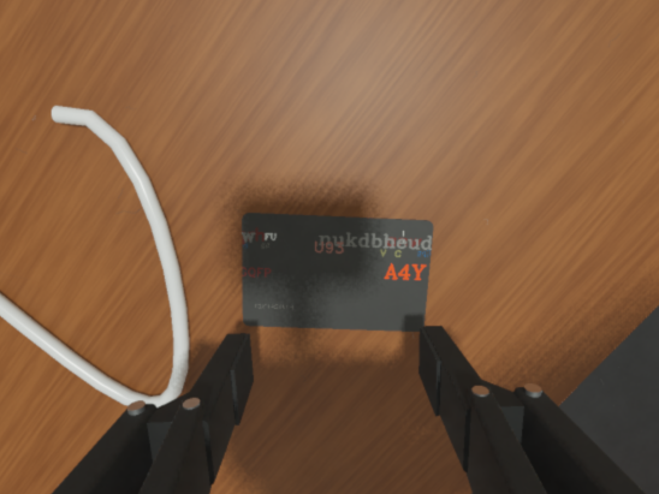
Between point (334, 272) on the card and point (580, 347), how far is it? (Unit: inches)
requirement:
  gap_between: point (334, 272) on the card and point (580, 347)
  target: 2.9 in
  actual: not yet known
5 in

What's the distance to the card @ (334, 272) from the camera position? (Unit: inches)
7.4 in

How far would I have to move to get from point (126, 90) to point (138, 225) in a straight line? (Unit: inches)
2.2 in

